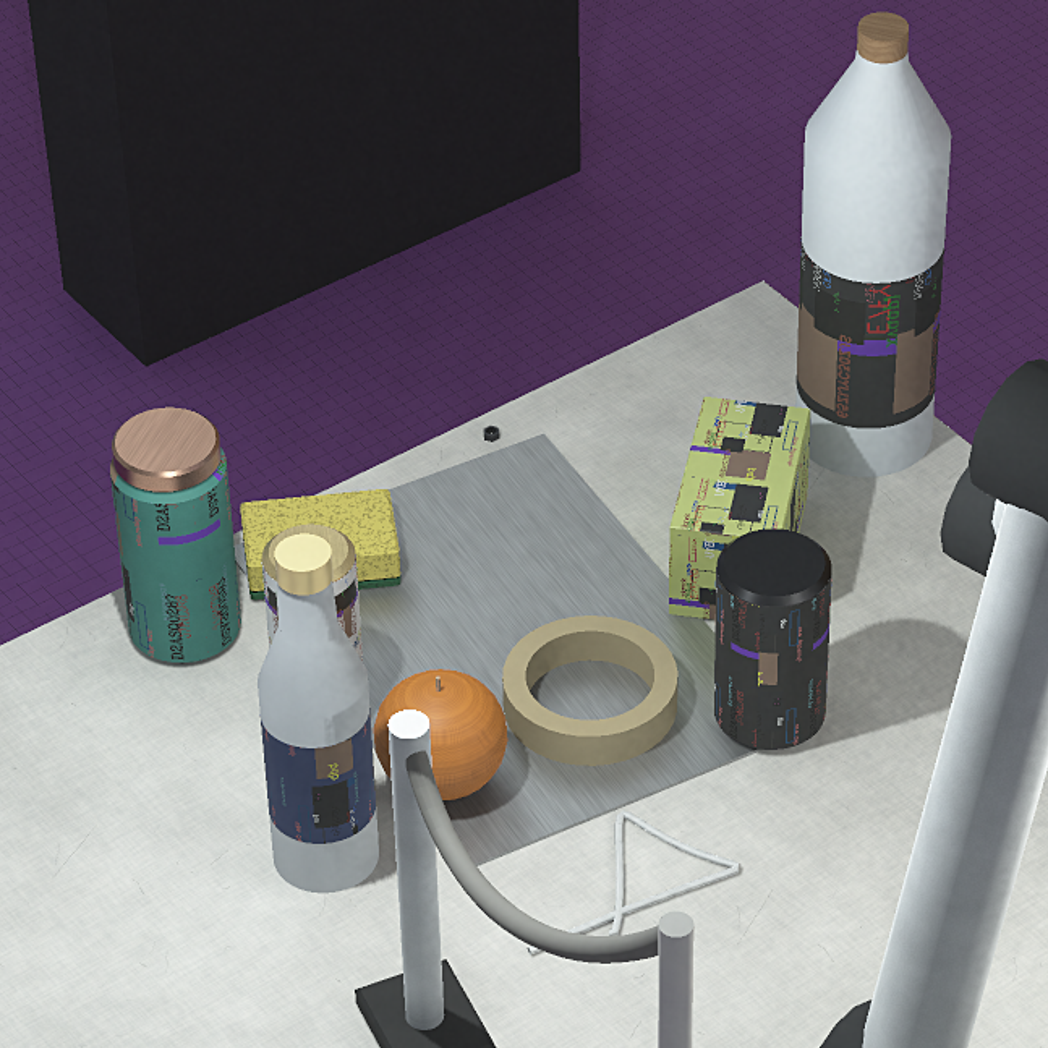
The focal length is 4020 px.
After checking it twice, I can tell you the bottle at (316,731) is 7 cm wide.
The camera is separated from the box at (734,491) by 288 cm.
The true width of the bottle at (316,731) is 7 cm.
